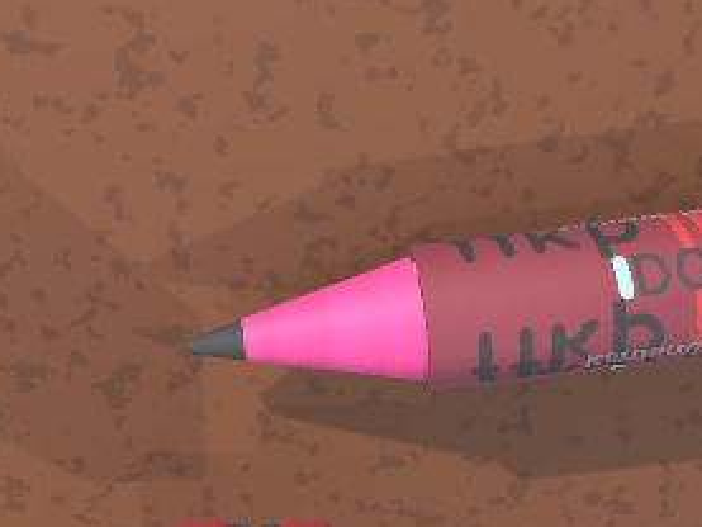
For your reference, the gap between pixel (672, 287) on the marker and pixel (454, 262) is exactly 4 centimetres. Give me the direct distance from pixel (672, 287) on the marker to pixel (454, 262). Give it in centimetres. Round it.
4 centimetres
